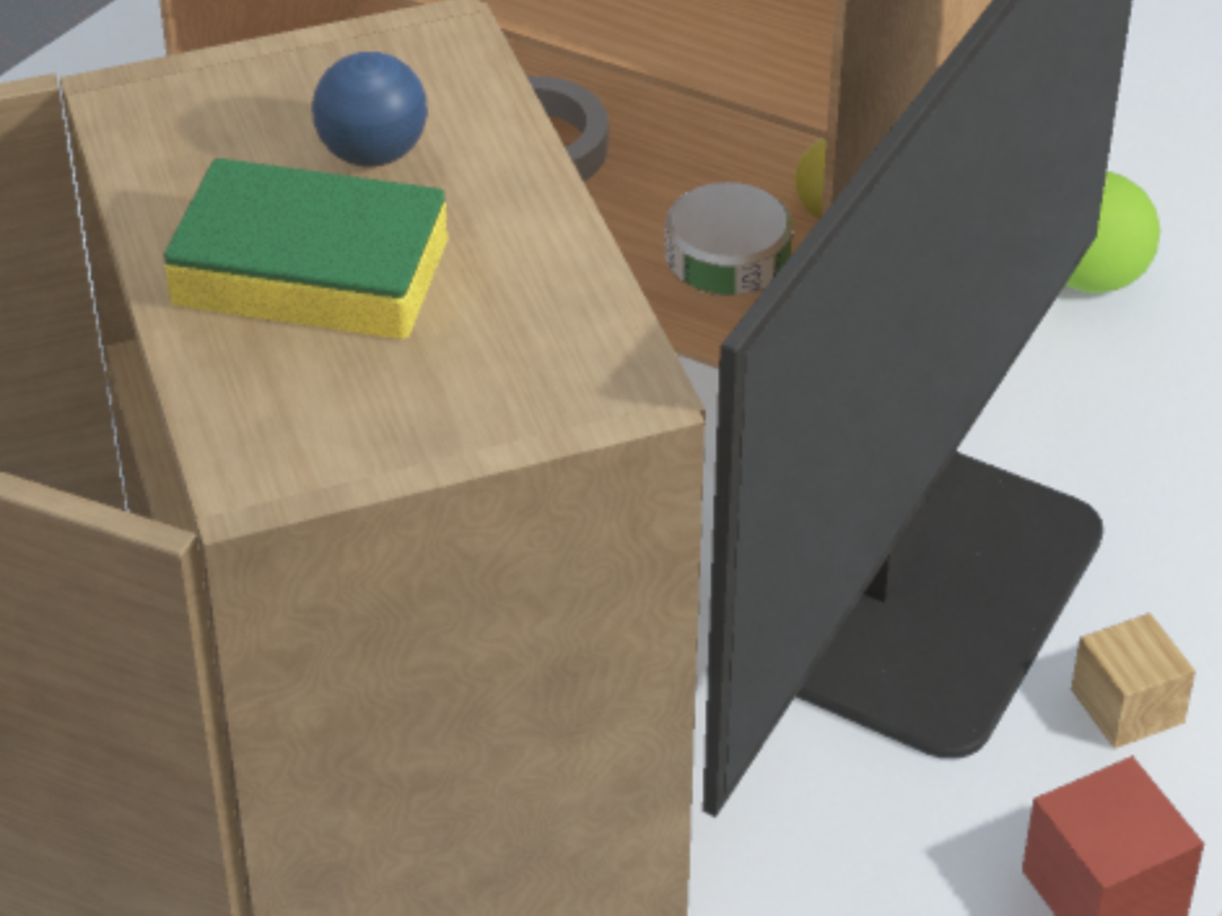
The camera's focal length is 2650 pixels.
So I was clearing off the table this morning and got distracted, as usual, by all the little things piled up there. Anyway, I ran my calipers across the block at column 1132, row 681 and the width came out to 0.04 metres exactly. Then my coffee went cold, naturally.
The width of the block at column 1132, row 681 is 0.04 metres.
